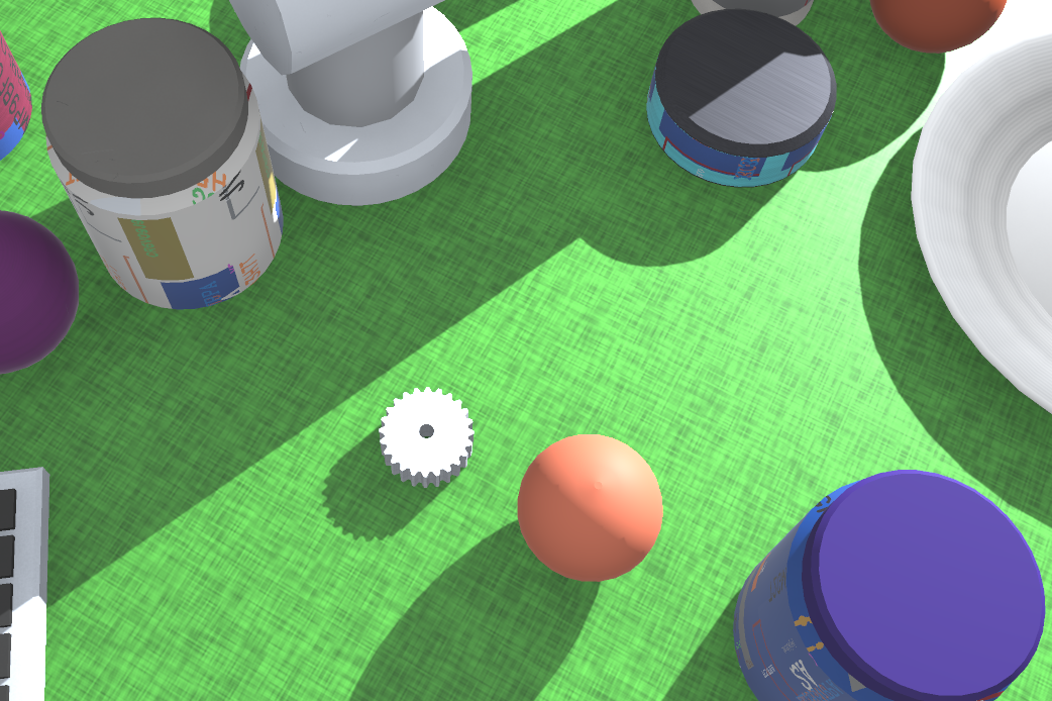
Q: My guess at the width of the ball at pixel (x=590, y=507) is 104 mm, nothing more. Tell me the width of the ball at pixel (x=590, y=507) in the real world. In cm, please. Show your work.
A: Depth ≈ 45.7 cm
Edge pixels: (517, 508), (661, 508)
Apparent span = 661 − 517 = 144 px
Focal length ≈ 1200 px
Actual span = depth × apparent span / focal length = 45.7 × 144 / 1200 = 5.5 cm
